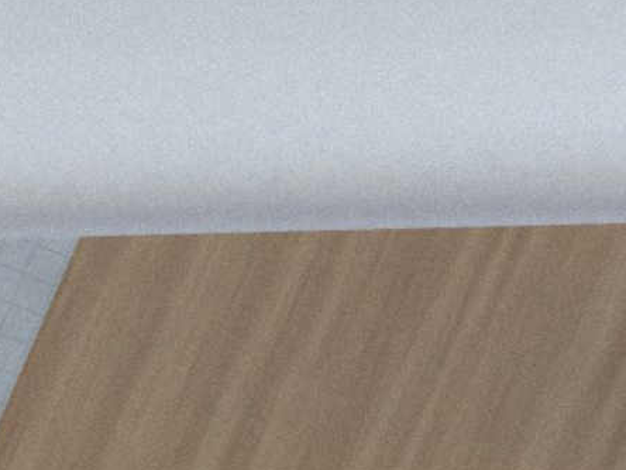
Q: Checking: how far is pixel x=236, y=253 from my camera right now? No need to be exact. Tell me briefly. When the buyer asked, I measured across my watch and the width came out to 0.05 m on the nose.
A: 1.32 m from the camera.
